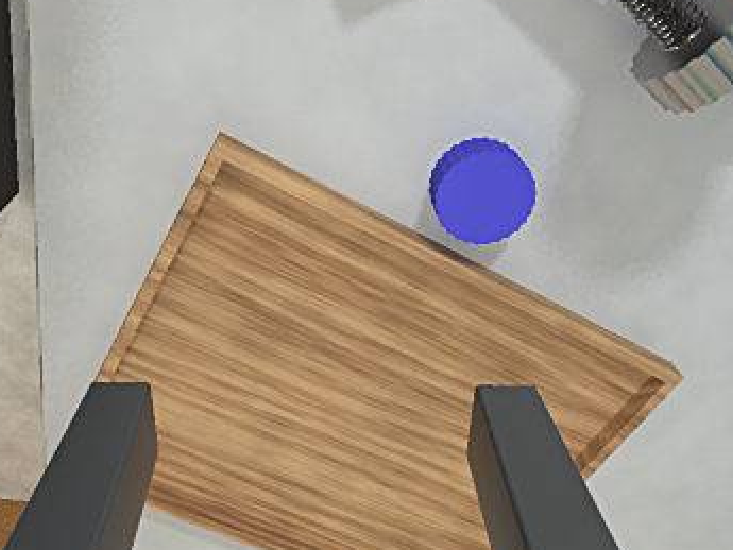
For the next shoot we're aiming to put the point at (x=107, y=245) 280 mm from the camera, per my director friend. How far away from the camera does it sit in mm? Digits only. 351
